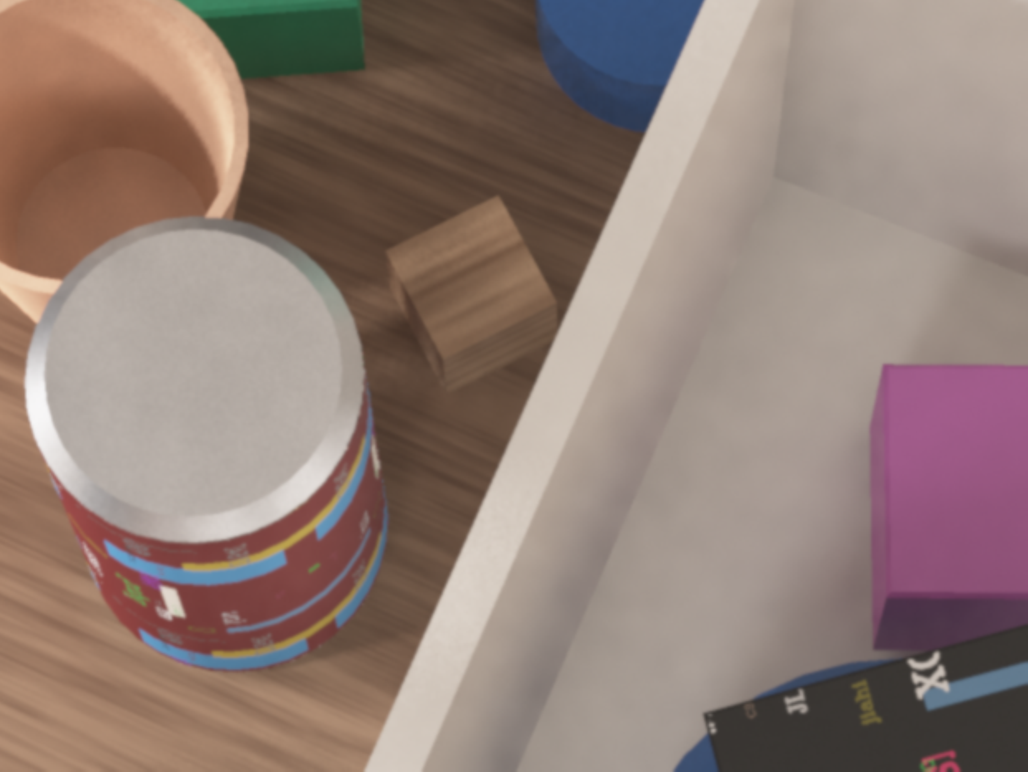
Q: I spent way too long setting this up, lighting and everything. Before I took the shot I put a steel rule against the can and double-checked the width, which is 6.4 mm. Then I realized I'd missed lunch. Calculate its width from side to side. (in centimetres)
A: That 6.4 mm doesn't fit this picture. I'd estimate 6.4 centimeters.
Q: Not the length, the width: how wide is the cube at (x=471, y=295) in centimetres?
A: 3 centimeters
